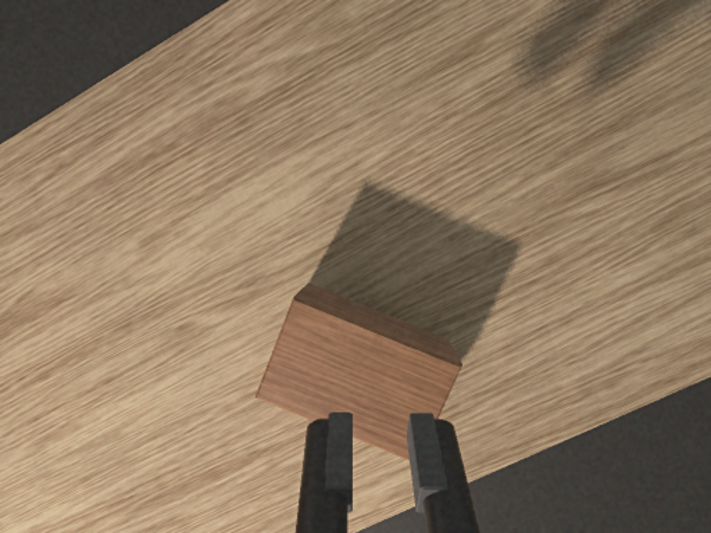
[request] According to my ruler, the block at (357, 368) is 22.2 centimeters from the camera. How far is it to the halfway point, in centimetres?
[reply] 11.1 centimeters.
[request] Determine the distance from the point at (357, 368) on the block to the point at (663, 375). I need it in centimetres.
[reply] About 20.3 centimeters.
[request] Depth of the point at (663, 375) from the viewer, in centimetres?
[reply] About 26.1 centimeters.
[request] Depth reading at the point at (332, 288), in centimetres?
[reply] About 26.7 centimeters.
